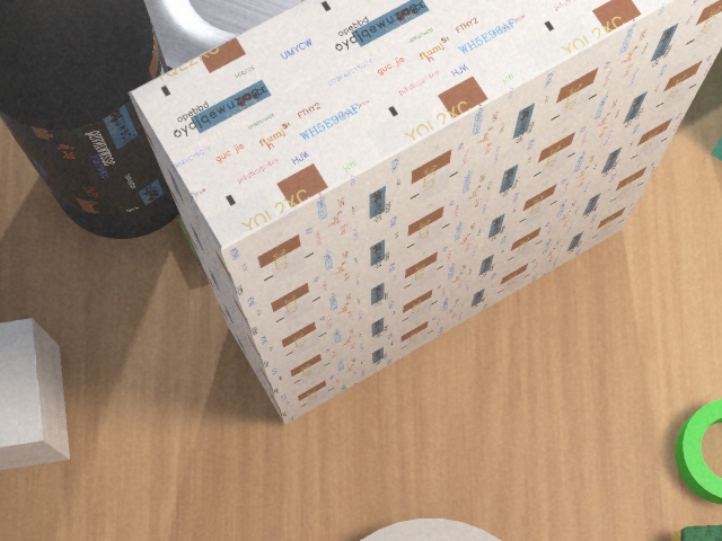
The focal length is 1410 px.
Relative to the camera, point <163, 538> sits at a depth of 0.684 m.
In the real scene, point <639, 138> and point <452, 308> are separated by 0.14 m, point to point.
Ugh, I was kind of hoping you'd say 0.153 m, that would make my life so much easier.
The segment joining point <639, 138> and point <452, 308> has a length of 0.14 m.
